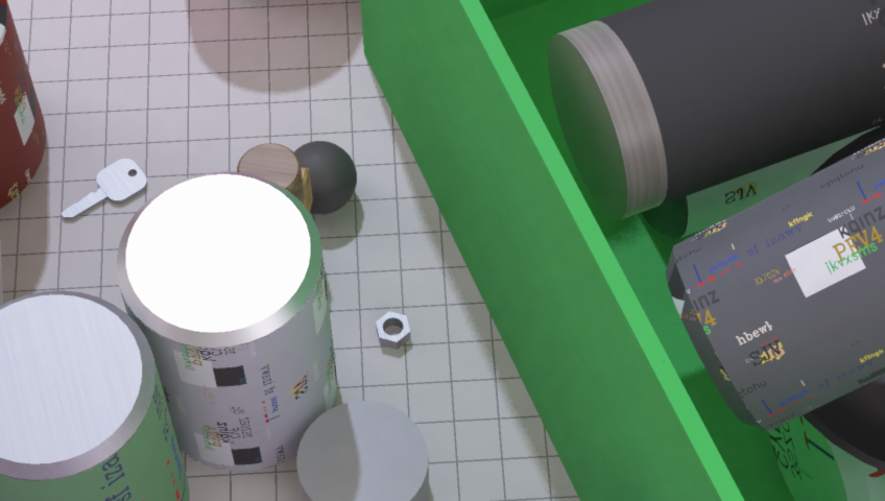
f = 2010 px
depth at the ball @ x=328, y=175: 32.8 inches.
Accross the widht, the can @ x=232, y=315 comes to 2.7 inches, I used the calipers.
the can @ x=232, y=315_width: 2.7 inches.
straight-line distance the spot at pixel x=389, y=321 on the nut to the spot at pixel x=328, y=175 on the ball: 2.7 inches.
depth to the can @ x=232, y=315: 28.7 inches.
